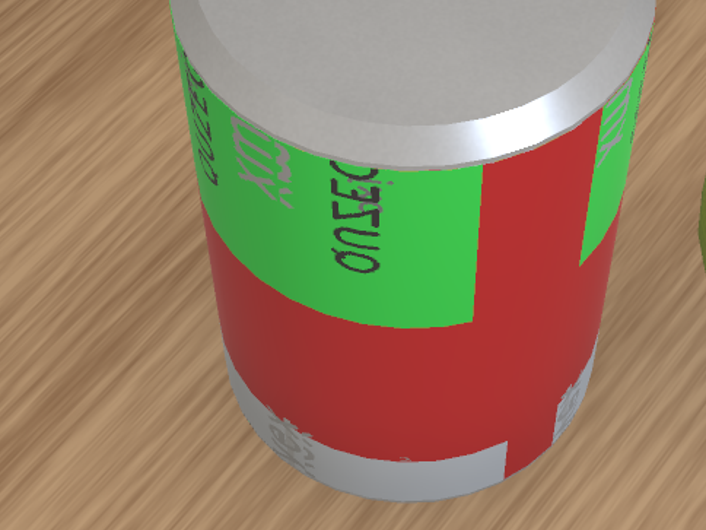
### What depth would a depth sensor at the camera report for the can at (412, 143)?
Around 23.9 centimeters.

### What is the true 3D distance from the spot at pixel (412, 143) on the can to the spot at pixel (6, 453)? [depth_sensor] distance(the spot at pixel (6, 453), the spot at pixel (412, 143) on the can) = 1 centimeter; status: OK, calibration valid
Roughly 13.4 centimeters. The 1 centimeter figure must have the wrong number or unit.

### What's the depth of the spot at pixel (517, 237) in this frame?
Depth: 25.8 centimeters.

